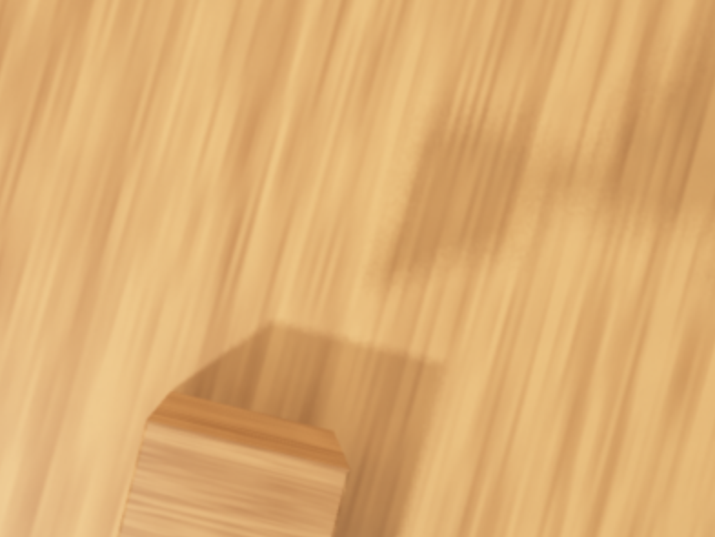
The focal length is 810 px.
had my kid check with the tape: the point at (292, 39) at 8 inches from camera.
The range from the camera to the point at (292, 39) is 8 inches.
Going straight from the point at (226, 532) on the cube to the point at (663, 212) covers 5 inches.
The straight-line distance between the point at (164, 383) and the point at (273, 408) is 1 inch.
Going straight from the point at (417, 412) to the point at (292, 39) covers 4 inches.
